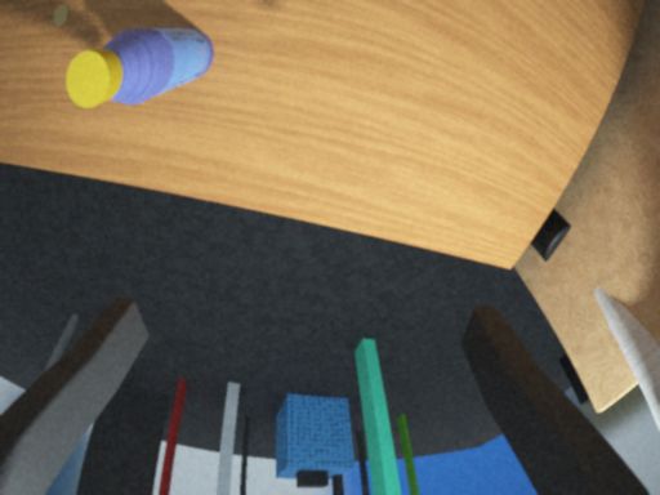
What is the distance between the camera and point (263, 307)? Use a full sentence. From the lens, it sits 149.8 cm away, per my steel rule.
The z-distance from the camera to point (263, 307) is 149.8 cm.
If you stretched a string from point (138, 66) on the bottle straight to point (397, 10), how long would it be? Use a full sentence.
A string stretched from point (138, 66) on the bottle to point (397, 10) would measure 21.4 cm.
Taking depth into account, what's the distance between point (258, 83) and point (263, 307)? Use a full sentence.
Between point (258, 83) and point (263, 307), the distance is 135.8 cm.
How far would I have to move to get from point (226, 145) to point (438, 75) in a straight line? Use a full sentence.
The Euclidean distance from point (226, 145) to point (438, 75) measures 21.7 cm.
